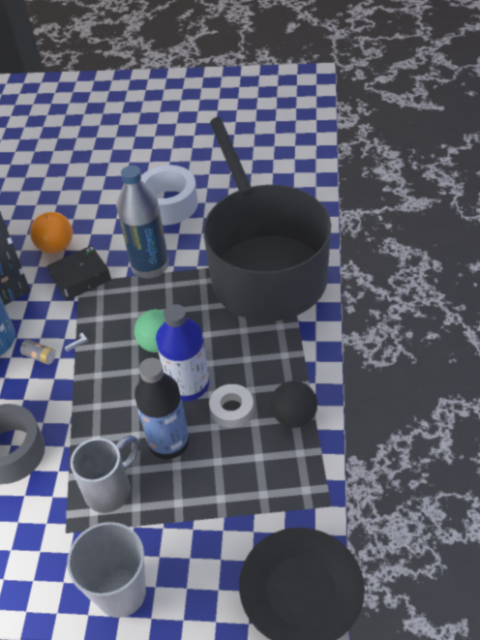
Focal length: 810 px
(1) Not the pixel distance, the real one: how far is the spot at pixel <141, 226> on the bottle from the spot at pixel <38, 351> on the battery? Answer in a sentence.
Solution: It's about 25.7 cm.
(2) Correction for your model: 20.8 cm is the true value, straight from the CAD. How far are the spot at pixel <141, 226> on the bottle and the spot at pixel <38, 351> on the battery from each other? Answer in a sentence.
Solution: I get 20.8 cm.
